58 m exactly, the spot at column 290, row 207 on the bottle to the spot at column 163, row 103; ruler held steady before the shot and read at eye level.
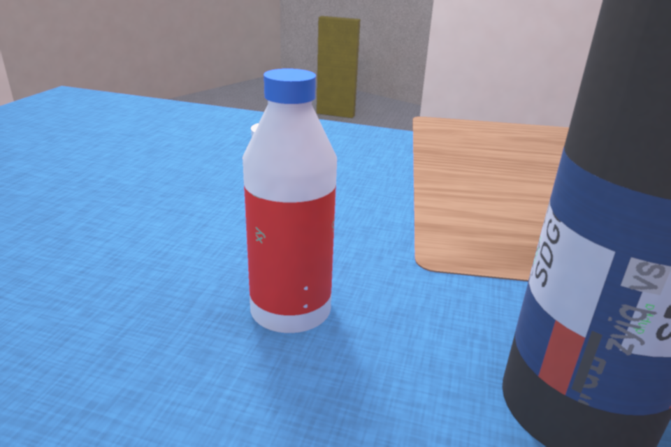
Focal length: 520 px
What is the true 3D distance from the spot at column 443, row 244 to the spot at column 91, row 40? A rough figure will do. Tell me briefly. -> approx 363 cm
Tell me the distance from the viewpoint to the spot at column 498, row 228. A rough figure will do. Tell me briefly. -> Roughly 50 cm from the viewpoint.
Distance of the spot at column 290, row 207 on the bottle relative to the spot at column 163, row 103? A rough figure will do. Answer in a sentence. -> It looks closer to 58 cm, so I'd double-check that 58 m.
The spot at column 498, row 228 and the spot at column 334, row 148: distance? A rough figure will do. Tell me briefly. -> About 25 cm apart.
